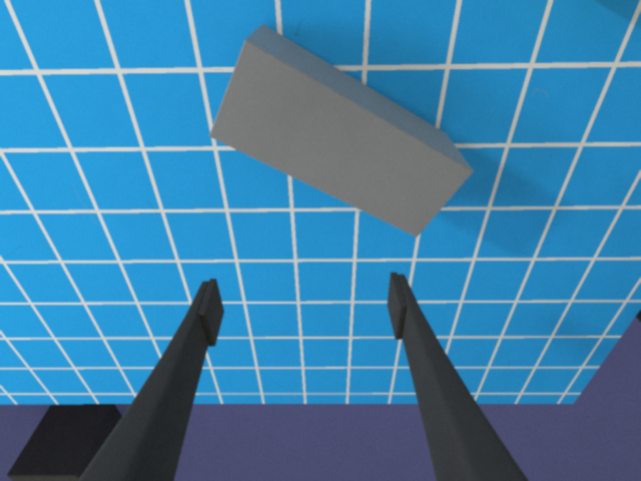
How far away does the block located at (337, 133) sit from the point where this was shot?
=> 15.2 centimeters
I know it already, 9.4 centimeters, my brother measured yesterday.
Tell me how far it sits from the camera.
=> 9.4 centimeters
